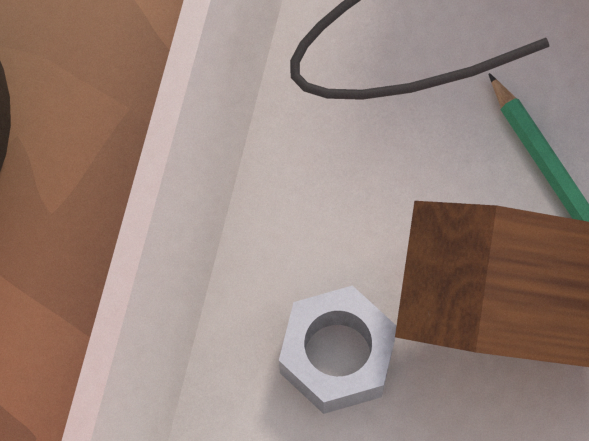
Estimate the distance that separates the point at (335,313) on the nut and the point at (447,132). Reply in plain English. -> Straight-line distance, the point at (335,313) on the nut to the point at (447,132): 8.9cm.
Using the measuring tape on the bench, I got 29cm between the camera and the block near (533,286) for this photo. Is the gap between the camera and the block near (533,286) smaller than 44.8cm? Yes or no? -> yes
